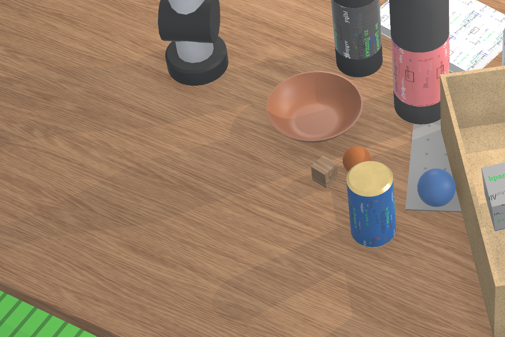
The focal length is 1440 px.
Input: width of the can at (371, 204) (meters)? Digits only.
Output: 0.06
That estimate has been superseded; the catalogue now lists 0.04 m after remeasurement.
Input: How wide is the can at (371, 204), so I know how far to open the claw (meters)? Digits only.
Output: 0.04
